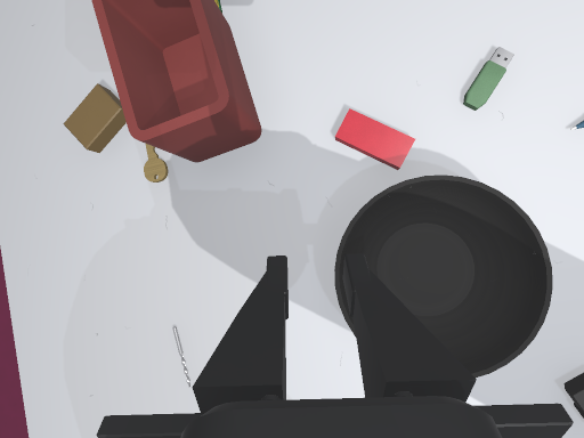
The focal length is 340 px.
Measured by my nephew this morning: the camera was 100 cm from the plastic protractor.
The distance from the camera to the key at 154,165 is 28.4 cm.
